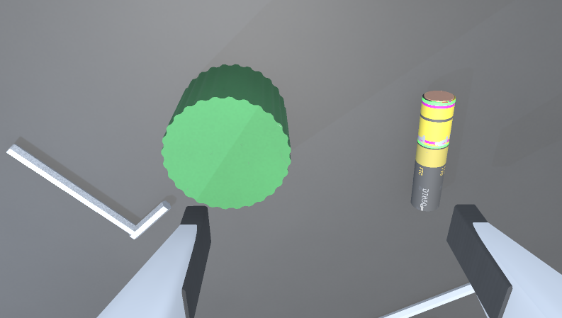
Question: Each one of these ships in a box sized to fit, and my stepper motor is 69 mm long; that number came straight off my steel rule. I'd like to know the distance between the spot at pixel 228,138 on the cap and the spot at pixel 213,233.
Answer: 65 mm

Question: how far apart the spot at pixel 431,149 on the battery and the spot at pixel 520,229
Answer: 68 mm

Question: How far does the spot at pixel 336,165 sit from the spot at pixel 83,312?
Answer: 132 mm

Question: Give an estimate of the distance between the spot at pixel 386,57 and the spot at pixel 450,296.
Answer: 117 mm

